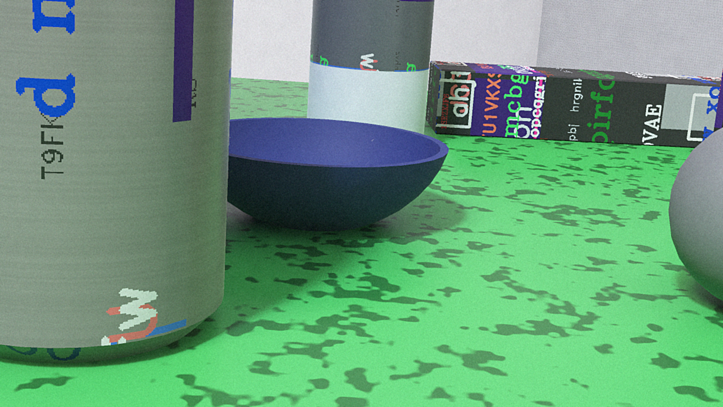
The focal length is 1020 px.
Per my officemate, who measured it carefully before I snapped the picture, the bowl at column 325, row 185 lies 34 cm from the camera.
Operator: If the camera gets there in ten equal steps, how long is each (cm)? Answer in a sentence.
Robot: That would be 3.4 cm.
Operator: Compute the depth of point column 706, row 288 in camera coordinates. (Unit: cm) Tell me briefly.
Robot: 30.8 cm.
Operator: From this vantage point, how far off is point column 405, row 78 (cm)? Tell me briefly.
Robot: 51.8 cm from the camera.
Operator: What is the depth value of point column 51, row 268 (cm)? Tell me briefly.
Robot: 22.9 cm from the camera.
